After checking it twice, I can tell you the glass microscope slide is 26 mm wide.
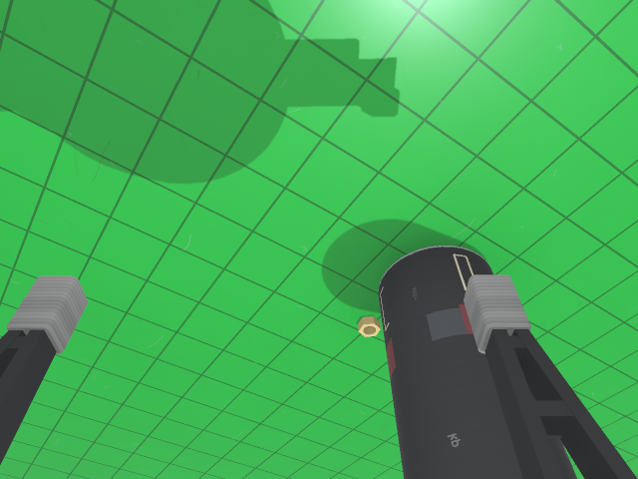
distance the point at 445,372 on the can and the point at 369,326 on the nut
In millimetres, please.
About 88 mm apart.

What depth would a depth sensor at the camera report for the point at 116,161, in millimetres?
188 mm or so.

